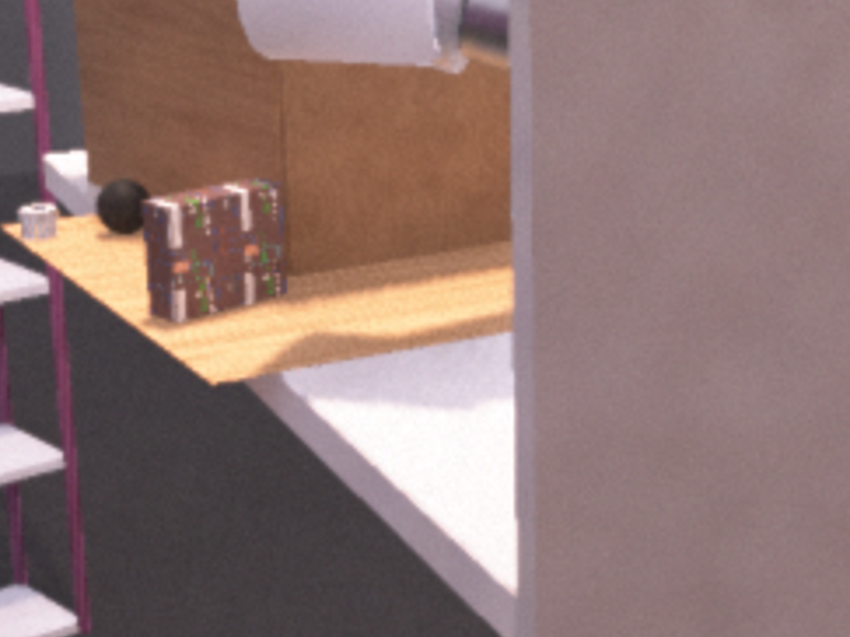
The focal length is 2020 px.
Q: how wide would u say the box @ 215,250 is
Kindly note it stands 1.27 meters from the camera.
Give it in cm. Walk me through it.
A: Depth ≈ 127.0 cm (as stated)
Edge pixels: (145, 255), (281, 245)
Size in pixels = sqrt((281 - 145)^2 + (255 - 245)^2) = 136 px
Actual size = depth * size in pixels / focal length = 127.0 * 136 / 2020 = 8.6 cm
